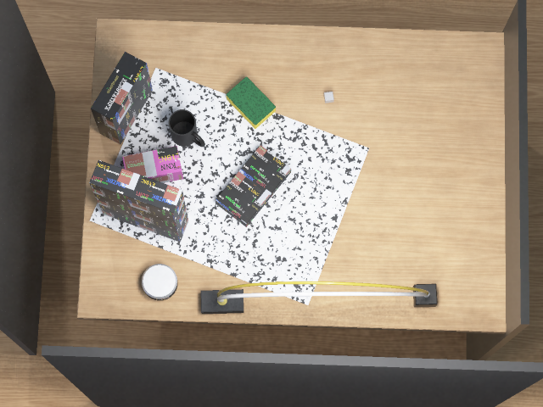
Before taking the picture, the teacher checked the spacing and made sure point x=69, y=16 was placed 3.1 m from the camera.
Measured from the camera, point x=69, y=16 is 3.1 m away.
